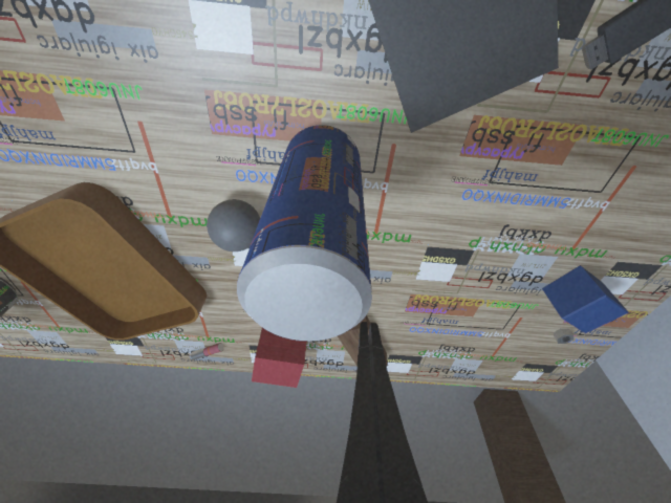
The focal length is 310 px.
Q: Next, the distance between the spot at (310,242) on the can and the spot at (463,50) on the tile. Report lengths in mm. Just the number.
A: 153
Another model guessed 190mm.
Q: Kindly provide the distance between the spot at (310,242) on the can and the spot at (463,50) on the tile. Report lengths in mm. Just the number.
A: 153
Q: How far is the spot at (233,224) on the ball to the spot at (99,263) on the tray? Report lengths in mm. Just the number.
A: 168
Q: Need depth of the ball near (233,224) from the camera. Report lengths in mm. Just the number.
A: 217
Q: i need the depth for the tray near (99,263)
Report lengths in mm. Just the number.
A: 288
